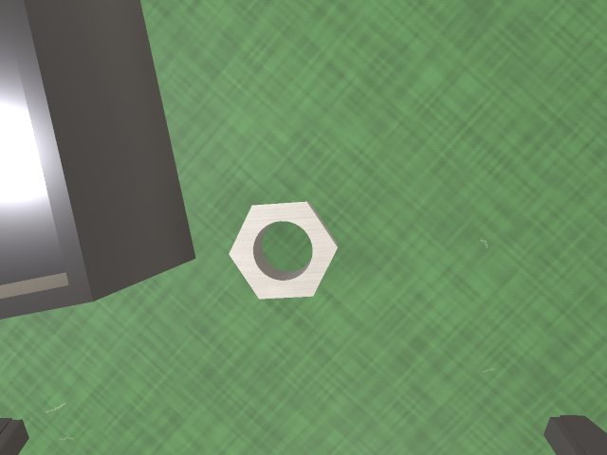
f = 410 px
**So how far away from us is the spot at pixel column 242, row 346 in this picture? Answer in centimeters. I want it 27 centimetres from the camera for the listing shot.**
19

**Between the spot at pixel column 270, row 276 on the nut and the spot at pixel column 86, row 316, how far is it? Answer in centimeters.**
9.6

